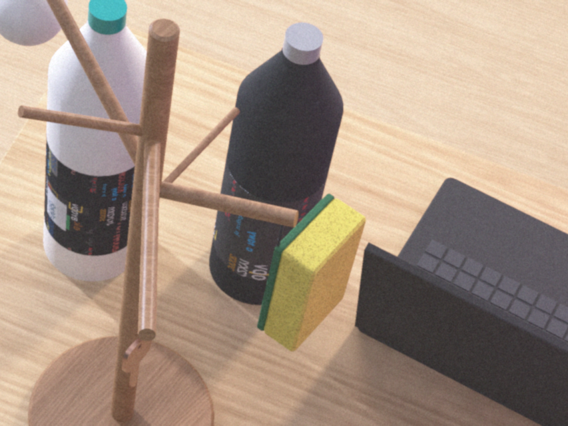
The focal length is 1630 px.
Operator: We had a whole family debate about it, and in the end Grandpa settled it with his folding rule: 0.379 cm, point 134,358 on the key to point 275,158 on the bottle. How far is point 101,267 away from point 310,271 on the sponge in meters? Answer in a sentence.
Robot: That's roughly 0.376 metres.
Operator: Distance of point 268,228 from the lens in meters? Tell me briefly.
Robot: Close to 1.392 metres.
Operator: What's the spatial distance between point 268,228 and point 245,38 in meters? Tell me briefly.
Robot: roughly 1.436 metres
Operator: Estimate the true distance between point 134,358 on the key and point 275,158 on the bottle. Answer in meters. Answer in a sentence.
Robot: It looks closer to 0.379 metres, so I'd double-check that 0.379 cm.
